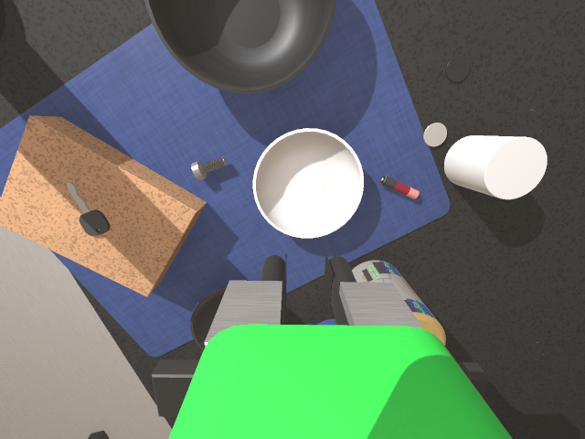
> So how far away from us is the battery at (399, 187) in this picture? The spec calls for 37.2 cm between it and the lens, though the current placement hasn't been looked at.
It's 30 cm away.
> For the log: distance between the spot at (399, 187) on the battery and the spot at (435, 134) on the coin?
Looks like 6.6 cm.
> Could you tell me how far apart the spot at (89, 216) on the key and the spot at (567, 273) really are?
It comes to 57.4 cm.
